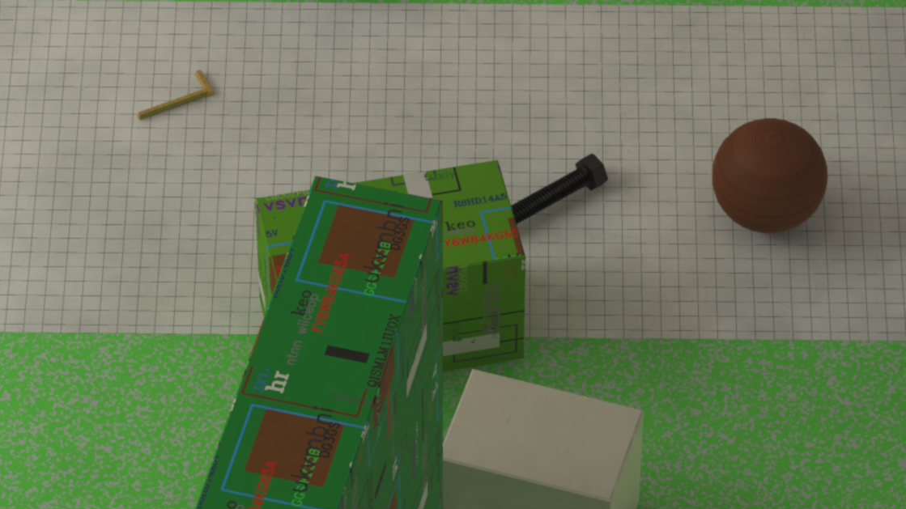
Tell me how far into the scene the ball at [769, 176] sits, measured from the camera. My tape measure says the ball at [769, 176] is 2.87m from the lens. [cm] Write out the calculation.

Distance ≈ 287.0 cm (given)
Answer: 287.0 cm
